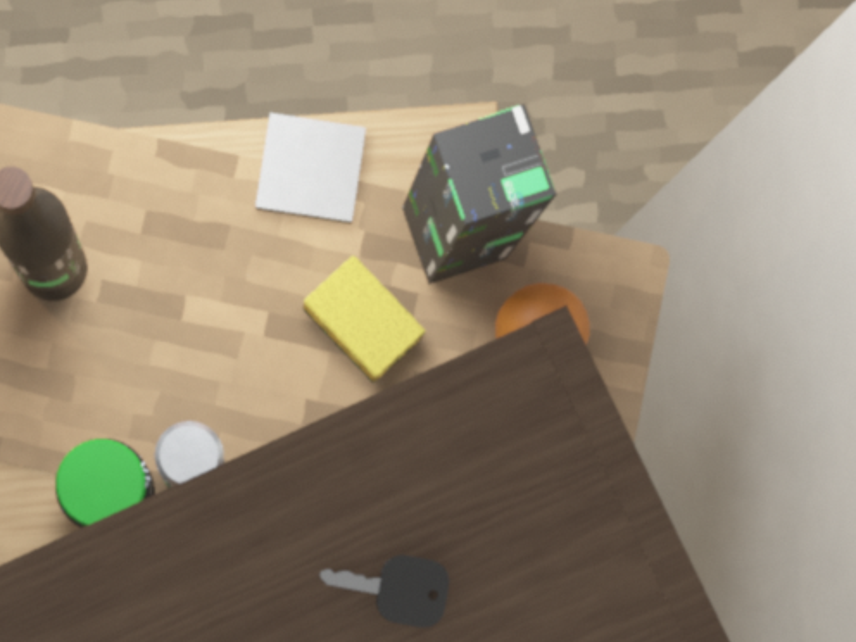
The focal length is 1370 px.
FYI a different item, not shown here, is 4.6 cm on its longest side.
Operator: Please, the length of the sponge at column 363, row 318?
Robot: 9 cm
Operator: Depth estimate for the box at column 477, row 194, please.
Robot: 100.6 cm
